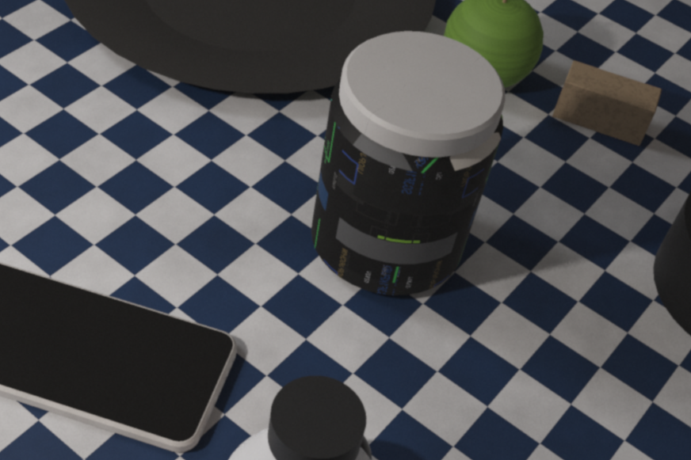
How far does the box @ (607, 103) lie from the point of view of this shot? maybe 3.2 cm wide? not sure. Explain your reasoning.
True size ≈ 3.8 cm
Edge pixels: (597, 132), (616, 75)
Size in pixels = √((616 - 597)² + (132 - 75)²) = 60 px
Focal length ≈ 1020 px
Depth = focal length · true size / size in pixels = 1020 · 3.8 / 60 = 64.6 cm
